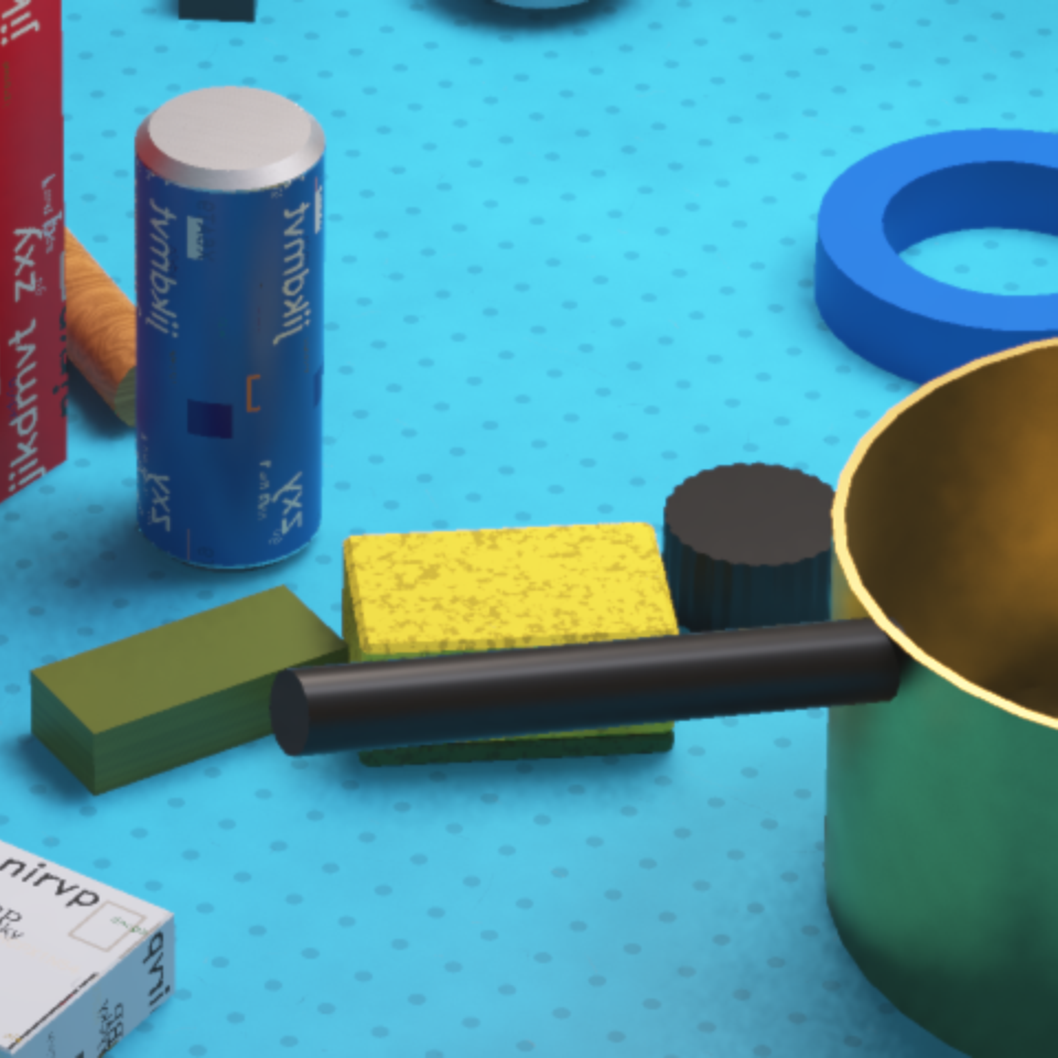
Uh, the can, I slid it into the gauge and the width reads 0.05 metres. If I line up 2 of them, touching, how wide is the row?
0.1 metres

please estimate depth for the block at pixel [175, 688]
1.98 metres

